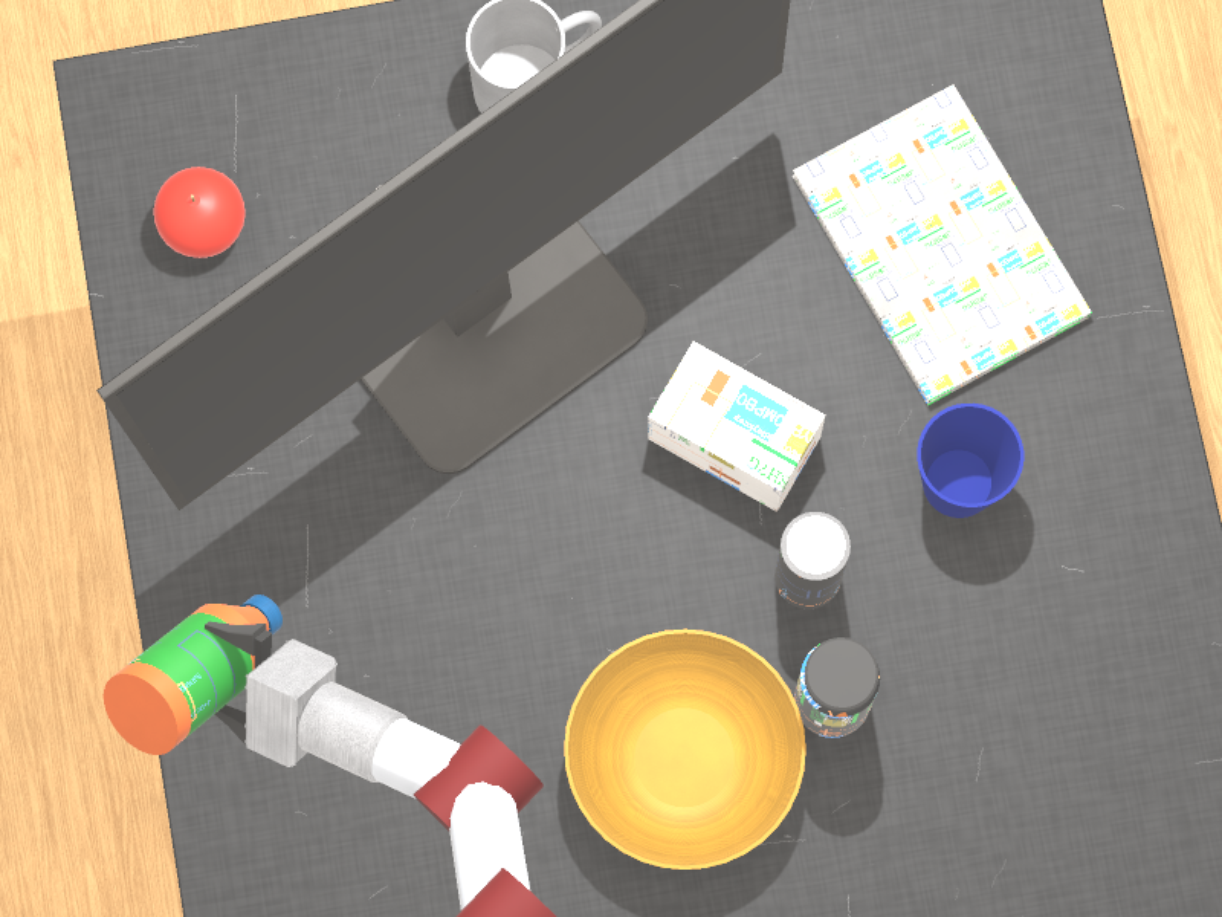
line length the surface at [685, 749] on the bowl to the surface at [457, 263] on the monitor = 0.44m
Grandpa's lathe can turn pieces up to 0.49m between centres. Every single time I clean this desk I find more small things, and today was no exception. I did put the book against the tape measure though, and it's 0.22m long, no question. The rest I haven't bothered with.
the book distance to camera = 2.64m
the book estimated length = 0.22m
